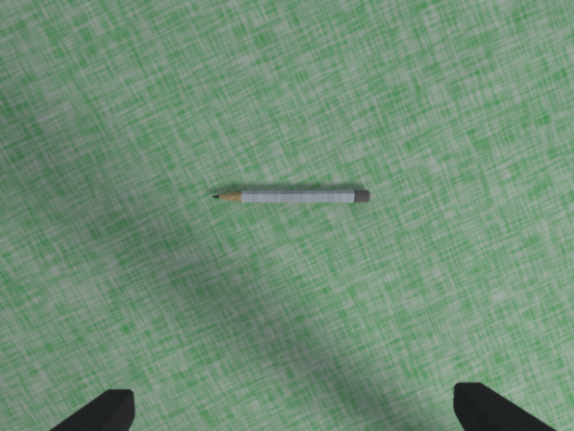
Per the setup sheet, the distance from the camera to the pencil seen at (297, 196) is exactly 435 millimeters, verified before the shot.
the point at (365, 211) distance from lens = 452 millimeters
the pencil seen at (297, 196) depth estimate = 435 millimeters
